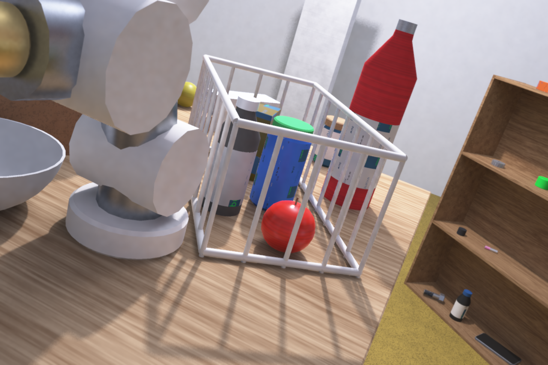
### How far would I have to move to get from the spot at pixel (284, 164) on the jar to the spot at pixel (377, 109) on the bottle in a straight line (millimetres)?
Around 191 millimeters.

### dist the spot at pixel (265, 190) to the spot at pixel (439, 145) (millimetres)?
Approximately 2897 millimeters.

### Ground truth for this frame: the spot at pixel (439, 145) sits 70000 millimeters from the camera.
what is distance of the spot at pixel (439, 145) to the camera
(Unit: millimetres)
70000 millimeters can't be right. It looks like about 3265 millimeters.

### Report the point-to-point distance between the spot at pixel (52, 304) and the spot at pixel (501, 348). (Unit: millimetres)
About 1711 millimeters.

